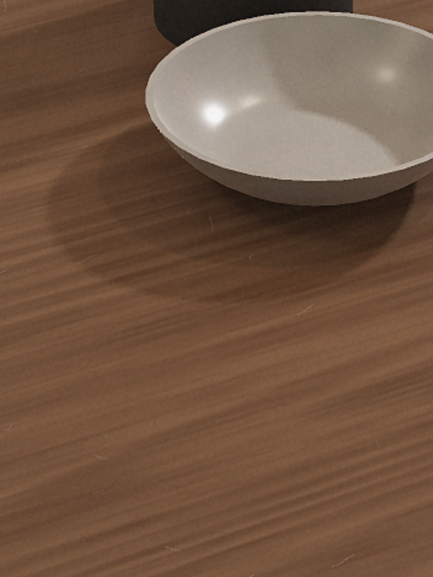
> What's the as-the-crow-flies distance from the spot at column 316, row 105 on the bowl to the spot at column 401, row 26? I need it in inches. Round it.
approx. 2 in
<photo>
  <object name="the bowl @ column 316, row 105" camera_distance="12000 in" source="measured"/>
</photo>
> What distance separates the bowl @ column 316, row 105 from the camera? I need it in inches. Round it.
That 12000 in doesn't fit this picture. I'd estimate 46 in.
